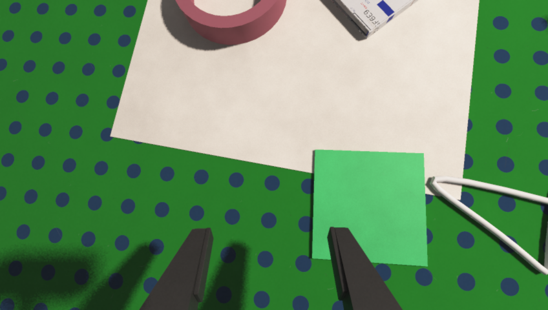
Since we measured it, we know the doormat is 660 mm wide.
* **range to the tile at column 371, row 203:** 199 mm
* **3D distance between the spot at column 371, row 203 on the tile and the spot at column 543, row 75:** 173 mm
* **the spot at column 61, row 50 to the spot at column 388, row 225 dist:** 328 mm
